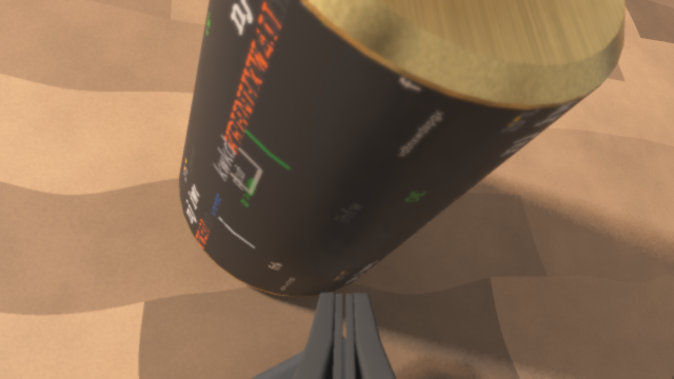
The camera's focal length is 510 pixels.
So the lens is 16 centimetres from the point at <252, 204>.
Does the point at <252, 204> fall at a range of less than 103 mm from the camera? No.
